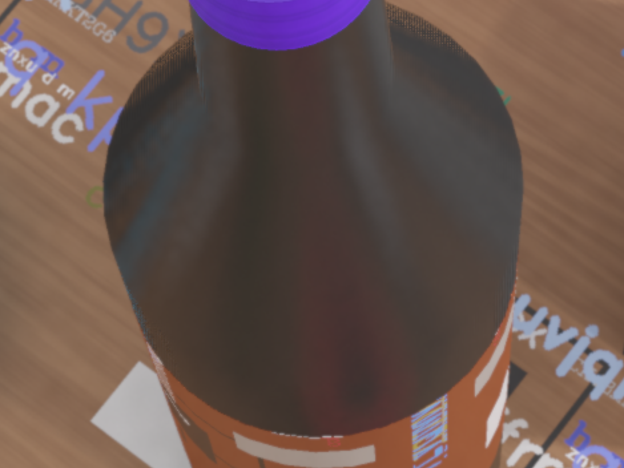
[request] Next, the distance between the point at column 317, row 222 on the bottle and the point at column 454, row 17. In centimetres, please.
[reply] 26.3 centimeters
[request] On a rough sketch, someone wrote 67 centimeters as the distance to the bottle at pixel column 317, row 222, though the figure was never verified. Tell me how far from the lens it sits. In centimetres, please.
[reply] 44.4 centimeters
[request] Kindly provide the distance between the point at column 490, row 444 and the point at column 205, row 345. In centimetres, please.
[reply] 13.7 centimeters
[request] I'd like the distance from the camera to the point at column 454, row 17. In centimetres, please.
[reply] 69.9 centimeters
